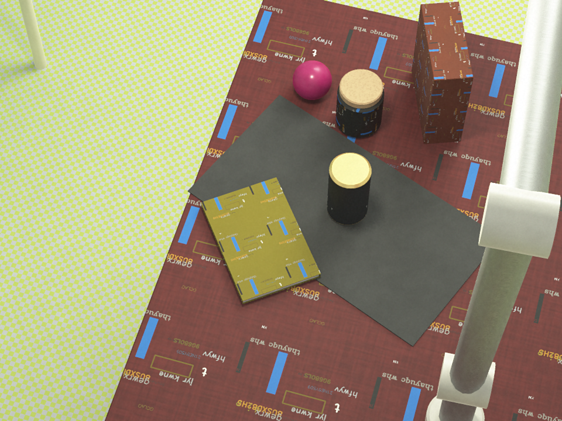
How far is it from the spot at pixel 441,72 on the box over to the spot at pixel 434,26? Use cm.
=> approx 9cm
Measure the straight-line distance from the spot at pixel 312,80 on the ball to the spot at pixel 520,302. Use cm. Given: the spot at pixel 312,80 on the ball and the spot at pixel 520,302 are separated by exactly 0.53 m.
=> From what you told me, 53cm.
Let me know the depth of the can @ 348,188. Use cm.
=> The camera is 231cm from the can @ 348,188.
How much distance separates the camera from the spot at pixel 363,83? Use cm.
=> That's 243cm.
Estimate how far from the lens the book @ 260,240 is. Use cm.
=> The camera is 238cm from the book @ 260,240.
